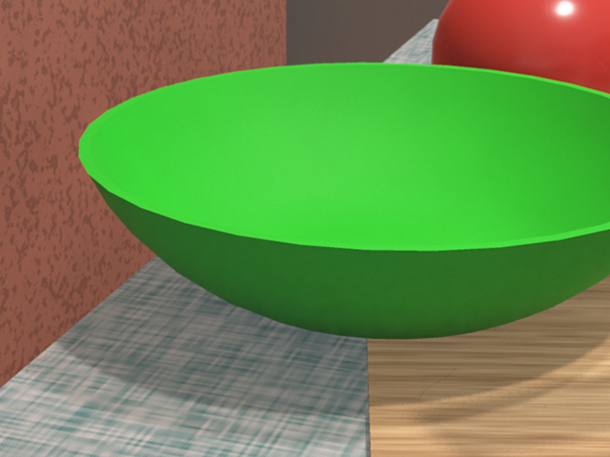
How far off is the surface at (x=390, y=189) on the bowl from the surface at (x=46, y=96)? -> 15.8 centimeters.
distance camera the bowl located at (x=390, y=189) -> 42.2 centimeters.
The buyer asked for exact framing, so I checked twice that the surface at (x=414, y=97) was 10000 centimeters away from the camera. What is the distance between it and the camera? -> 10000 centimeters can't be right. It looks like about 43.4 centimeters.
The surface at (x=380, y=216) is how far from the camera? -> 41.3 centimeters.
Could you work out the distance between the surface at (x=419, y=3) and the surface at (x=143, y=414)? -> 173.3 centimeters.
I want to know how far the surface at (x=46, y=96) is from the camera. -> 50.9 centimeters.
